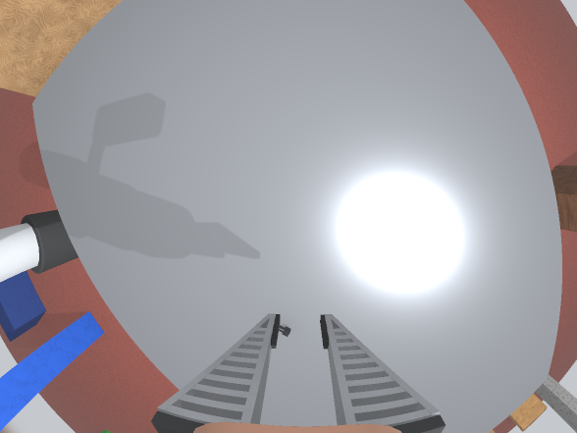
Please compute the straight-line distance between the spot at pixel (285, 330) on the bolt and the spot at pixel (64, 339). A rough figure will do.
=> 1.42 meters
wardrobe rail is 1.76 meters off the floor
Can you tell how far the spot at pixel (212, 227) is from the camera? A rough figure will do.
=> 0.21 meters
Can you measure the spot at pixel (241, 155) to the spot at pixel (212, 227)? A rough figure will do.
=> 0.07 meters
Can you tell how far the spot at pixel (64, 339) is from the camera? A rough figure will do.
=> 0.74 meters
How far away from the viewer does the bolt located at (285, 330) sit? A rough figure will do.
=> 0.22 meters
